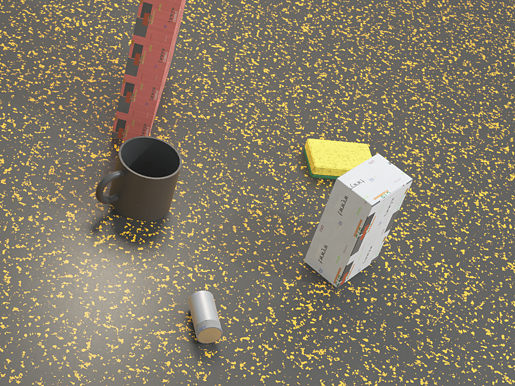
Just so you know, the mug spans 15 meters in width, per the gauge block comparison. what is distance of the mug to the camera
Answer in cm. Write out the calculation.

15 meters can't be right, so I'll go by the picture.
Physical size ≈ 9.0 cm
Edge pixels: (116, 162), (173, 194)
Size in the image = √((173 - 116)² + (194 - 162)²) = 65 px
Focal length ≈ 1140 px
Distance = focal length · physical size / size in the image = 1140 · 9.0 / 65 = 157.8 cm
